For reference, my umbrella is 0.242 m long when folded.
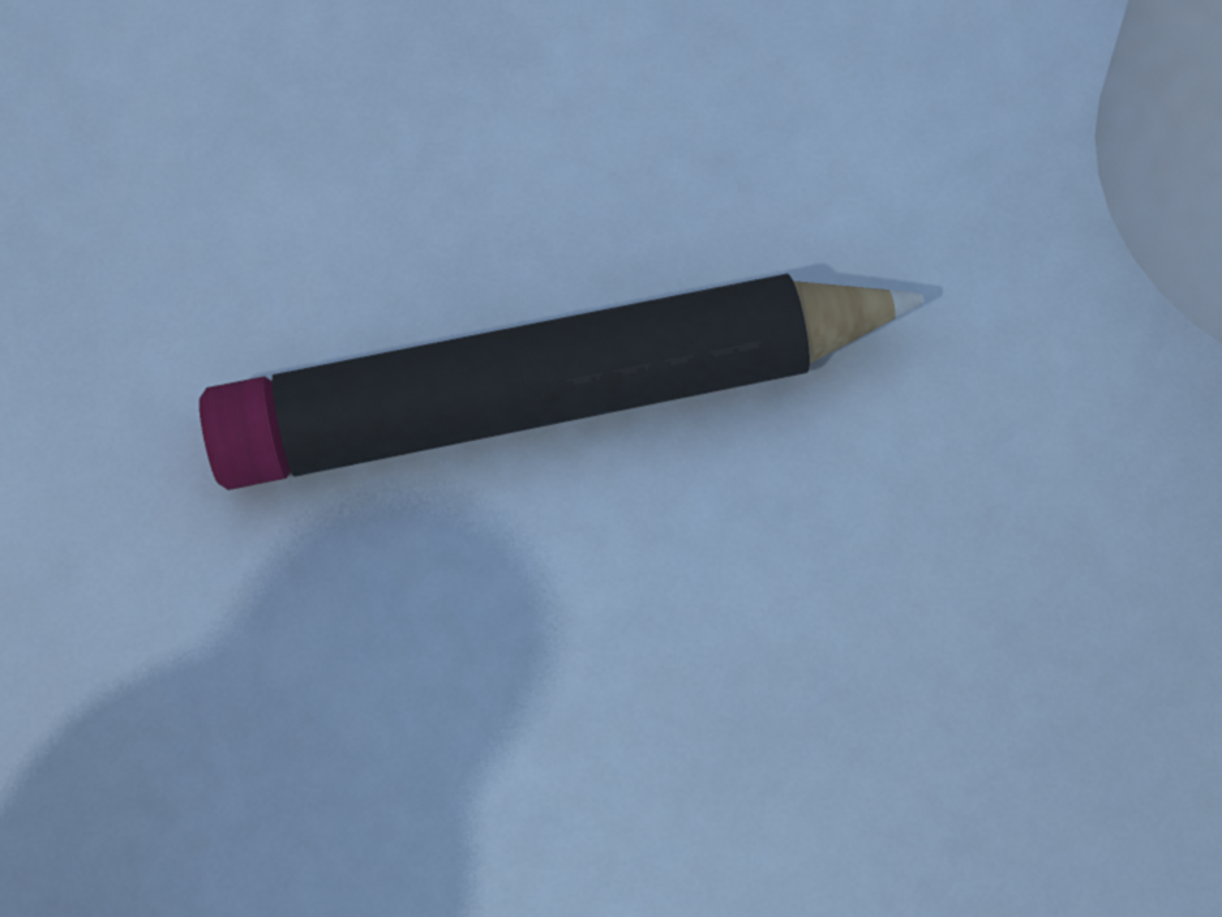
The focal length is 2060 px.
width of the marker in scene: 0.012 m
